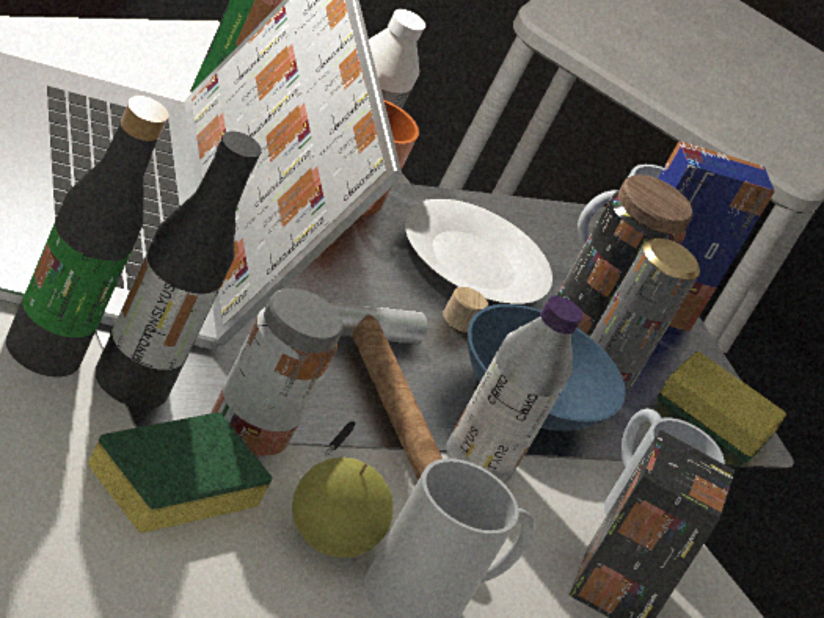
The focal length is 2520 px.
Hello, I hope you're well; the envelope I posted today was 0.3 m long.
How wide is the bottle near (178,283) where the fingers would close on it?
0.06 m.
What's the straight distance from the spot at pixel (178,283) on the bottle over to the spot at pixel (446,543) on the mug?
0.27 m.
